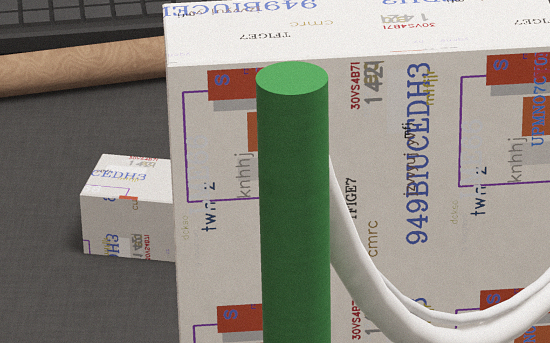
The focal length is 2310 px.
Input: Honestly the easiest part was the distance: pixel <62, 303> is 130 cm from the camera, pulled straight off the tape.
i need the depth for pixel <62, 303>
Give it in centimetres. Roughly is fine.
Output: 130 cm
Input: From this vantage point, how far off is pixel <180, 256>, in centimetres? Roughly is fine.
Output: approximately 107 cm
